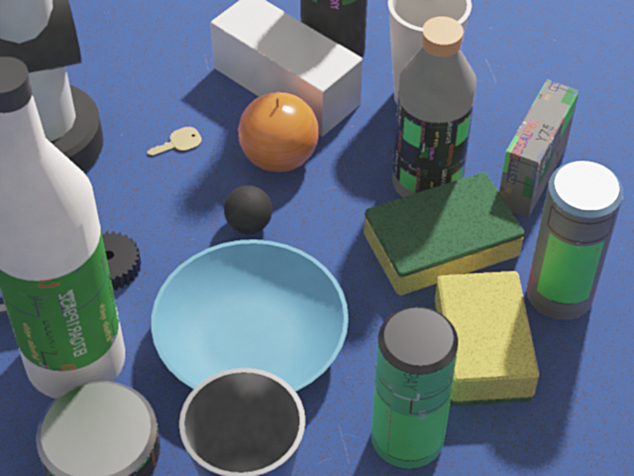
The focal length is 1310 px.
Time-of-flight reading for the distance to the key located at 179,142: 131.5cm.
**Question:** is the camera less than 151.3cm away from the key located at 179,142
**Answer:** yes

